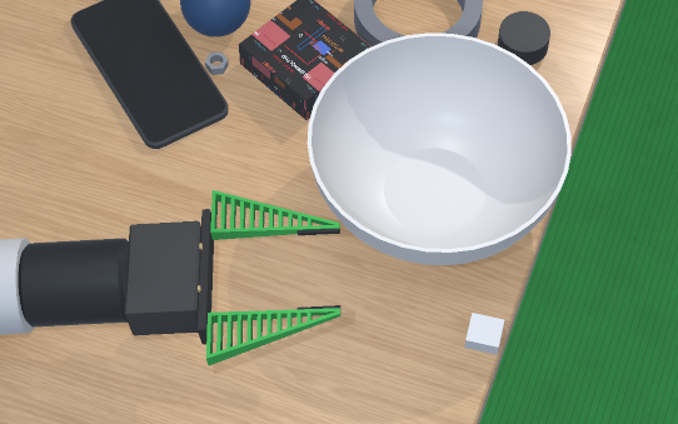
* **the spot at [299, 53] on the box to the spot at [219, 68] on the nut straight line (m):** 0.07
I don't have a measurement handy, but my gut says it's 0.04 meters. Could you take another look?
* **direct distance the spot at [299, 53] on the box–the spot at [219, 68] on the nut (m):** 0.07
